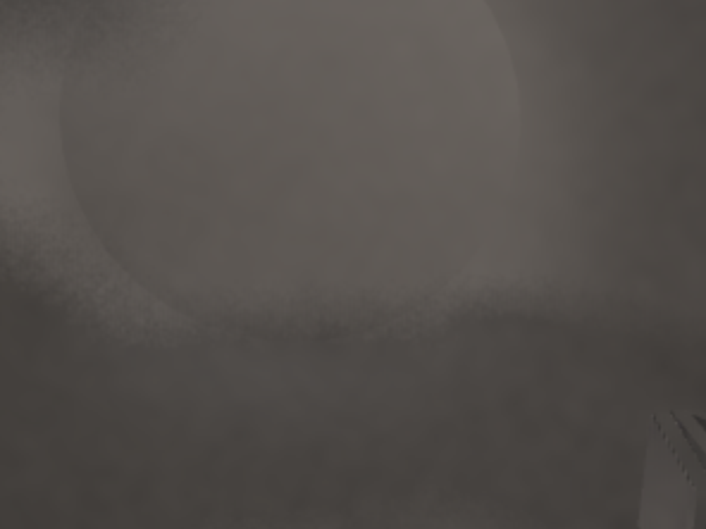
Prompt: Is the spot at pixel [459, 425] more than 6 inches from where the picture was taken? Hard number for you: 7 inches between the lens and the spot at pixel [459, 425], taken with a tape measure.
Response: yes

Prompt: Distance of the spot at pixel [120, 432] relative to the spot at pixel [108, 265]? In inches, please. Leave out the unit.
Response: 1

